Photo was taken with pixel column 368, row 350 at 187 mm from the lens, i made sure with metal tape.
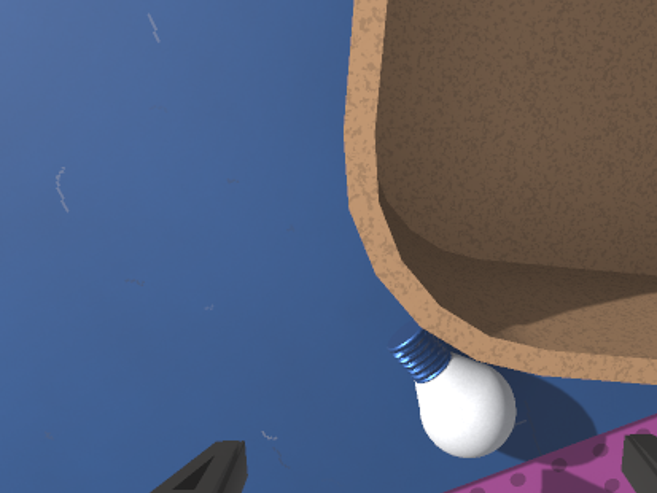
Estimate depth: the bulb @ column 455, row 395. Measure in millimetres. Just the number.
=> 163
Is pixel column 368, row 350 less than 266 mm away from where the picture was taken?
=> yep
